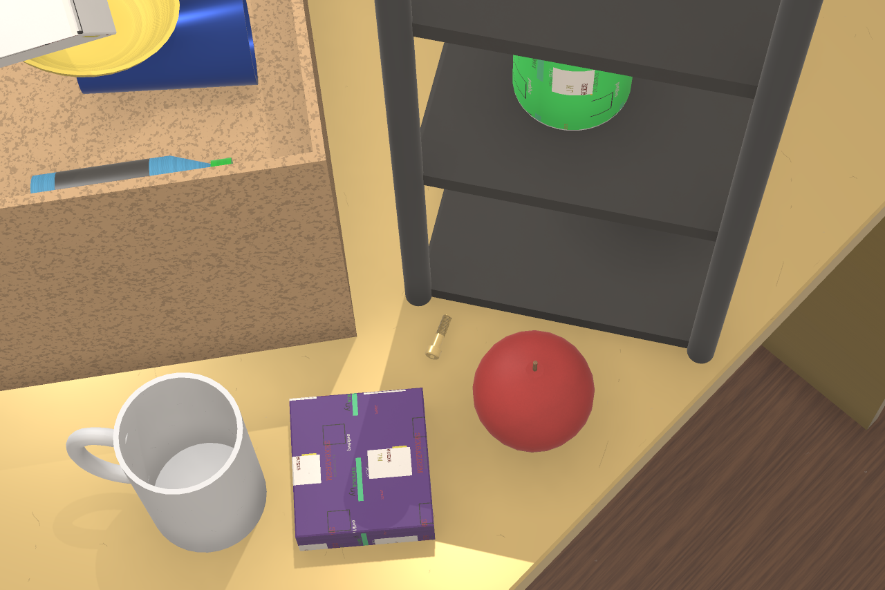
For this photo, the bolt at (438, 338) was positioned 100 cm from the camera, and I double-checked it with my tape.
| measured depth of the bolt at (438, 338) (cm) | 100 |
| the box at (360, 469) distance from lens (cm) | 94 |
